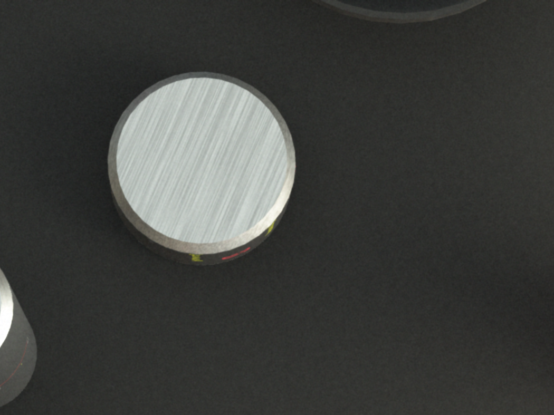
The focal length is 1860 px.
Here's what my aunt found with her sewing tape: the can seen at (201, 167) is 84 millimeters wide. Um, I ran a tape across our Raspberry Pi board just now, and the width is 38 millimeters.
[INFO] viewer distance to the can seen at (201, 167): 833 millimeters
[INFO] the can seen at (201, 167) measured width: 84 millimeters
